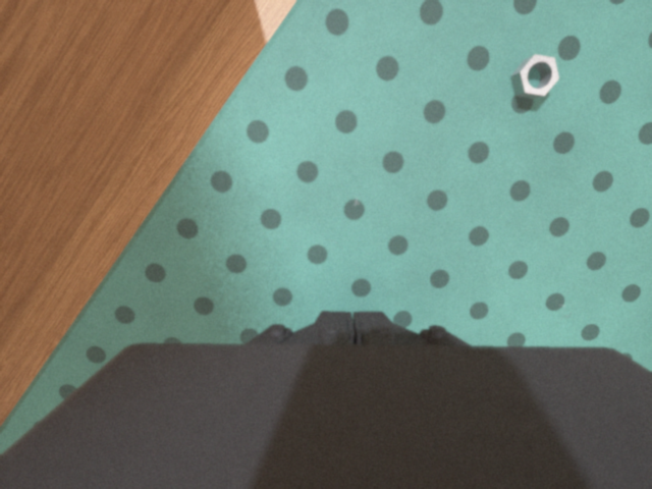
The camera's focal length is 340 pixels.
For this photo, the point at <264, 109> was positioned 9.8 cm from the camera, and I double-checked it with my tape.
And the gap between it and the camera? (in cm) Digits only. 9.8
